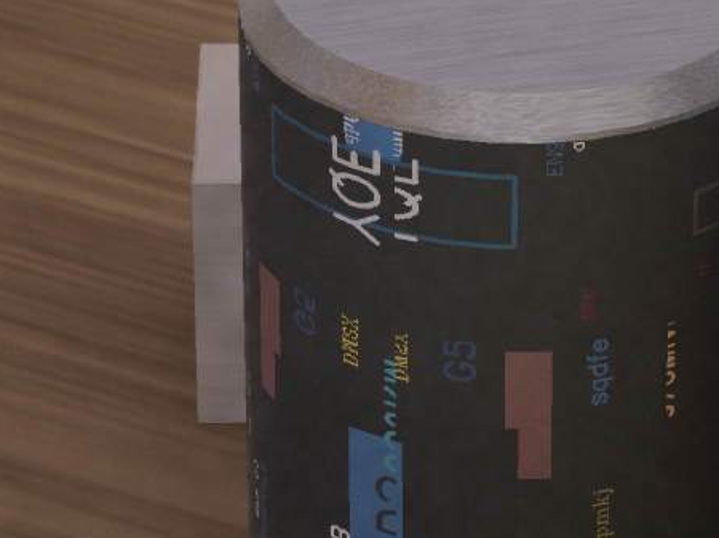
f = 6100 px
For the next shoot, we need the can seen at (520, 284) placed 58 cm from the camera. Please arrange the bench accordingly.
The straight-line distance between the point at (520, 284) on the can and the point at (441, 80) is 2.9 cm.
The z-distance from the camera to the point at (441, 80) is 77.3 cm.
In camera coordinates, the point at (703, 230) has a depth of 78.5 cm.
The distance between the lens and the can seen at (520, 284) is 78 cm.
